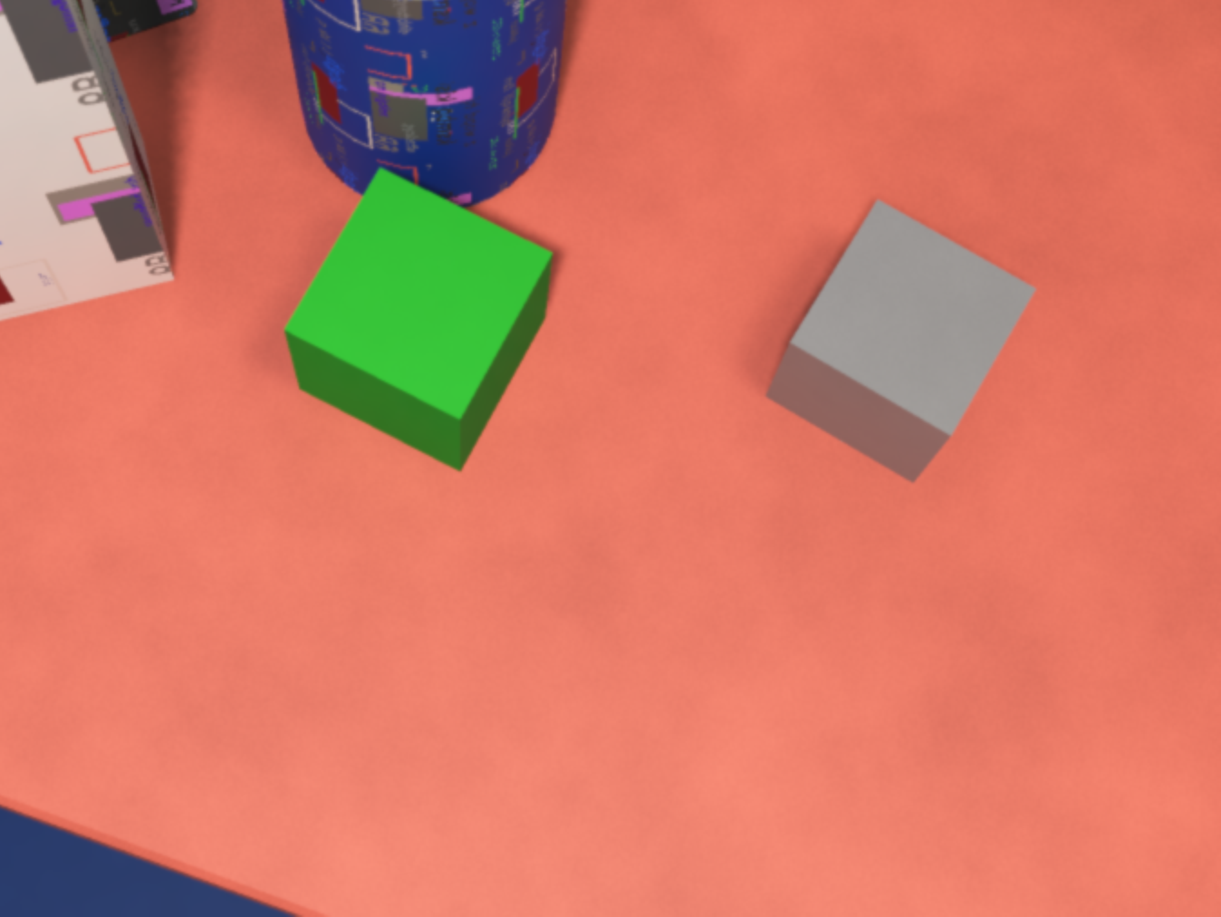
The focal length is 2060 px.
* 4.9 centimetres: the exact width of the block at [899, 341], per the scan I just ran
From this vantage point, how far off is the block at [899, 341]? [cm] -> 56 centimetres
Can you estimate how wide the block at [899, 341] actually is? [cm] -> 4.9 centimetres
